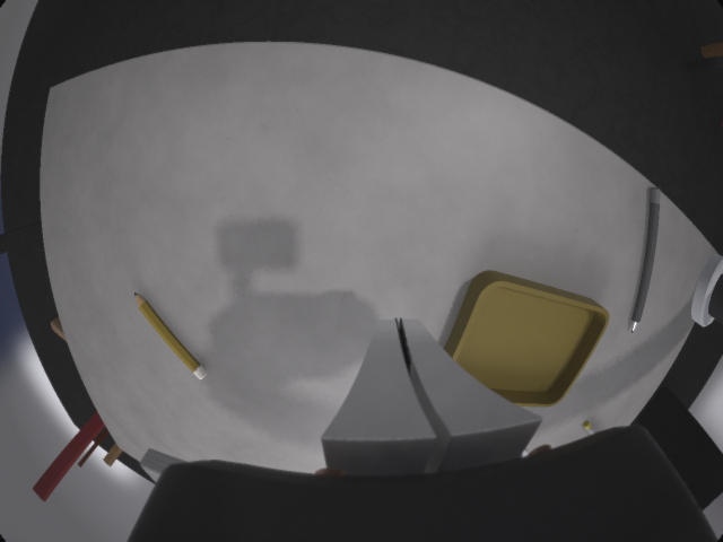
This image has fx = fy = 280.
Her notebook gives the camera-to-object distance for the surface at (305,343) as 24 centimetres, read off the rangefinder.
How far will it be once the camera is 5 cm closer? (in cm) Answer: 19 cm
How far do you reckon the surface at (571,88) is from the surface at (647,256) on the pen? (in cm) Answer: 145.4 cm
